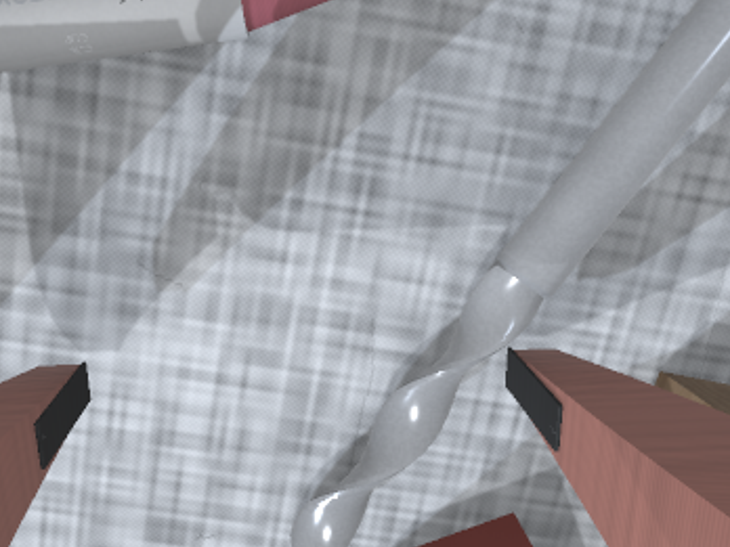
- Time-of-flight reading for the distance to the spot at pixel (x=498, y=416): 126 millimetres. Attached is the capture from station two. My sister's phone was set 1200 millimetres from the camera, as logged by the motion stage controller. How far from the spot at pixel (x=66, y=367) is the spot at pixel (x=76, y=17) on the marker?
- roughly 58 millimetres
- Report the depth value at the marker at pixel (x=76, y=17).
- roughly 84 millimetres
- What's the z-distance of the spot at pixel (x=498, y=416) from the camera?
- 126 millimetres
